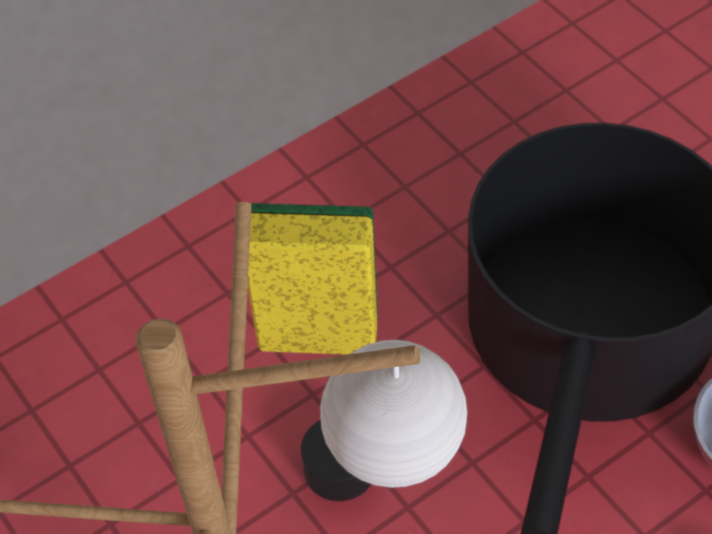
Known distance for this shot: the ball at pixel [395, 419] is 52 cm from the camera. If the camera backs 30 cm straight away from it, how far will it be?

82 cm

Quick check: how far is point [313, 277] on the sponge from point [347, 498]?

32.1 cm

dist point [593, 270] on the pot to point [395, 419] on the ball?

64.3 cm

